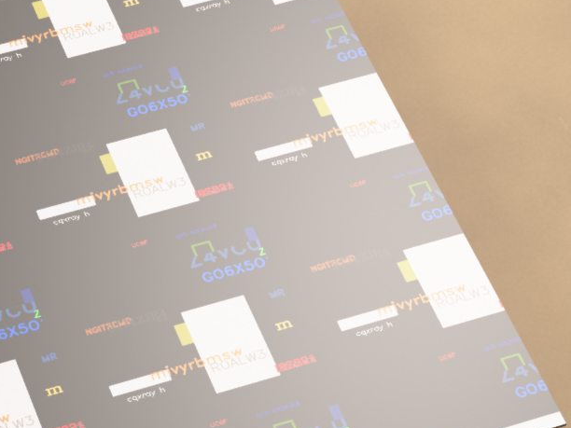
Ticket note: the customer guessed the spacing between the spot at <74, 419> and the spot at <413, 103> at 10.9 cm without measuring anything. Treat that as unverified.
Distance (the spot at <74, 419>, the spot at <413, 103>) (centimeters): 13.6
